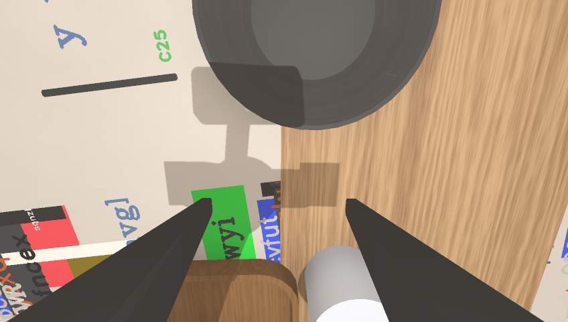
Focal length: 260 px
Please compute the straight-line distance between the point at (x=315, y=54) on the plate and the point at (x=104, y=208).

approximately 19.9 cm

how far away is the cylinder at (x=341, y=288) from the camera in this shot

approximately 17.4 cm

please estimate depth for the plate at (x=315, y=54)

approximately 17.1 cm

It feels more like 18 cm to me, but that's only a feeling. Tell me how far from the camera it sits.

approximately 17.1 cm

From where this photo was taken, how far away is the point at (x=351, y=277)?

approximately 18.1 cm

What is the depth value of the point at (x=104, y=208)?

approximately 20.7 cm

